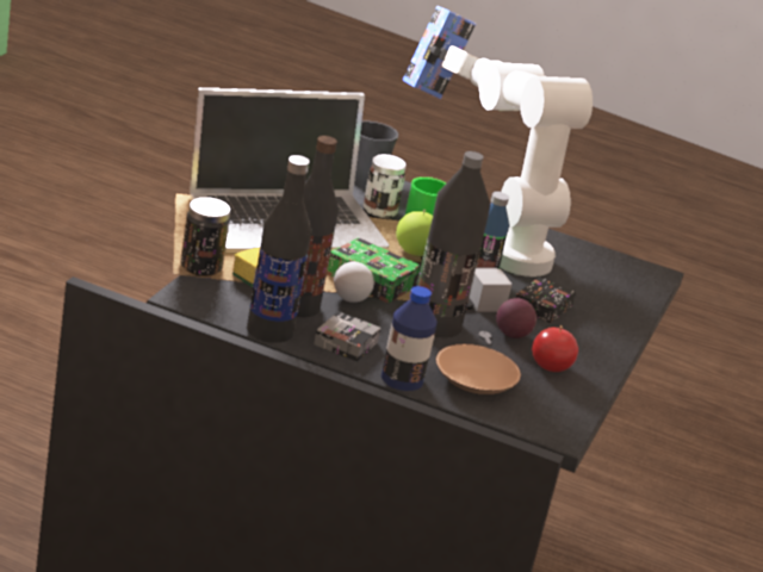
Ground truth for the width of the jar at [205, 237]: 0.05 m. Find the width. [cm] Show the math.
True size ≈ 5.0 cm (your figure)
There's nothing to calculate: the width is 5.0 cm.
